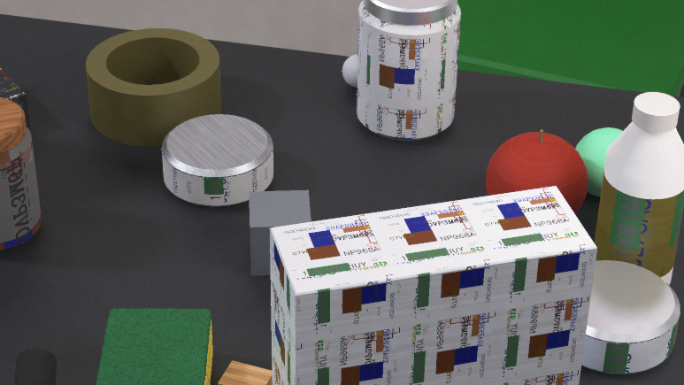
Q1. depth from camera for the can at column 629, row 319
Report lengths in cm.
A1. approx. 97.8cm

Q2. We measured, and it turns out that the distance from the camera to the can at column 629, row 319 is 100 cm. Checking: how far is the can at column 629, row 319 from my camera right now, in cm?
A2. 100cm

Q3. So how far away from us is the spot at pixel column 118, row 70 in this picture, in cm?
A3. approx. 127.2cm

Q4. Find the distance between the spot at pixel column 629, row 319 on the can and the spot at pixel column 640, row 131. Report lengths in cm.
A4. approx. 12.8cm

